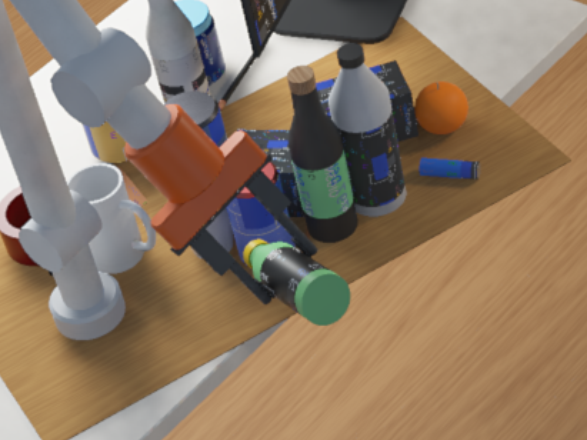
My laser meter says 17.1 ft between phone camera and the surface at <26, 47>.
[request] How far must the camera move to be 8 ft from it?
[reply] 9.1 ft
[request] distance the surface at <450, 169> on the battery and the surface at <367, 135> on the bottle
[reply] 0.6 ft
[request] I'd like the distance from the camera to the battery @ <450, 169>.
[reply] 9.4 ft
